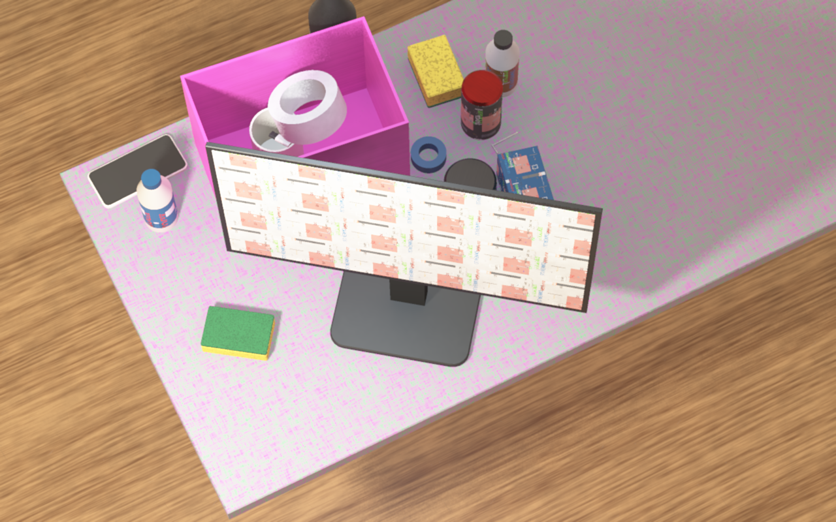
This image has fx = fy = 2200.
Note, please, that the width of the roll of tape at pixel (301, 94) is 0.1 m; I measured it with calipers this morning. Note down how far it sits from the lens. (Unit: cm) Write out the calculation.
Physical size = 10.0 cm (from the question)
Opposite edges: (275, 123), (340, 91)
Size in pixels = sqrt((340 - 275)^2 + (123 - 91)^2) = 72 px
Depth = focal length * physical size / size in pixels = 2200 * 10.0 / 72 = 305.6 cm
